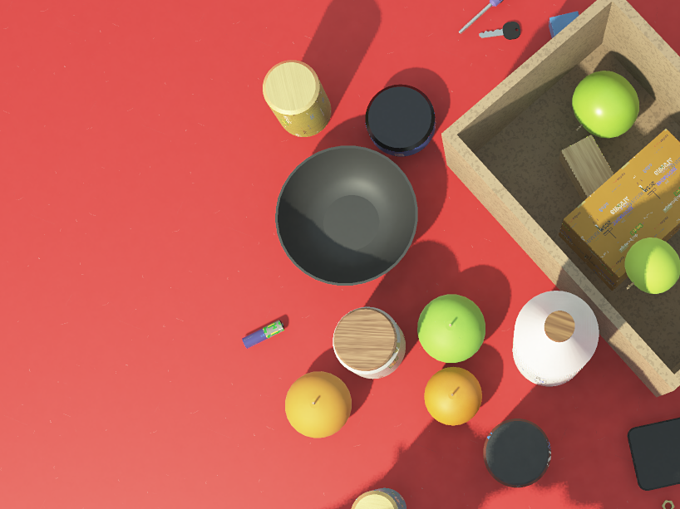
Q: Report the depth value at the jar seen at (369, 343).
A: approx. 1.55 meters
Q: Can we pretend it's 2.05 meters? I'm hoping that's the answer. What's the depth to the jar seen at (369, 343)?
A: approx. 1.55 meters
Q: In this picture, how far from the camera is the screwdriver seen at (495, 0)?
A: approx. 1.74 meters
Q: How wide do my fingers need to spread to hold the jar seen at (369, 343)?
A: approx. 0.09 meters
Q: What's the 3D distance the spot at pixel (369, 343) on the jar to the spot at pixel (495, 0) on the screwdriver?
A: approx. 0.47 meters
